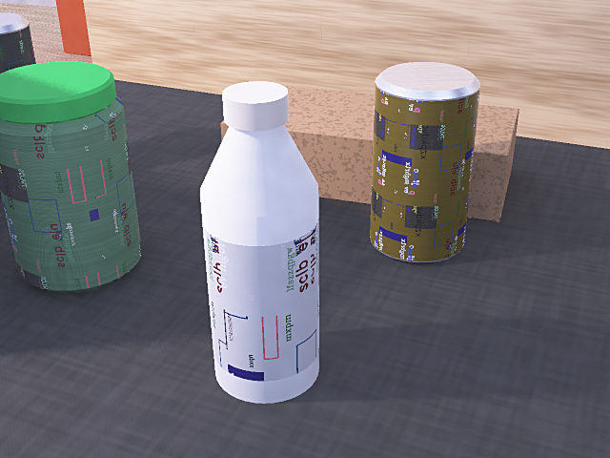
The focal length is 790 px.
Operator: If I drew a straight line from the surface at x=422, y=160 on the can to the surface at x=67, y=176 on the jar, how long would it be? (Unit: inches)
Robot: 8 inches
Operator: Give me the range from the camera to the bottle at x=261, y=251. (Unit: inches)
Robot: 14 inches
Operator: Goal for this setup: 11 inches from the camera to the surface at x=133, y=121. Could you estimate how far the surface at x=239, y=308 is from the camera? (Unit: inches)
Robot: 15 inches
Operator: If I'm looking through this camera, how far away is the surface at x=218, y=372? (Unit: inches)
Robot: 17 inches
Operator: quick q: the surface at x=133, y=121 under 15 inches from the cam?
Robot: nope
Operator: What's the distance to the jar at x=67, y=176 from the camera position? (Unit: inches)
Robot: 18 inches
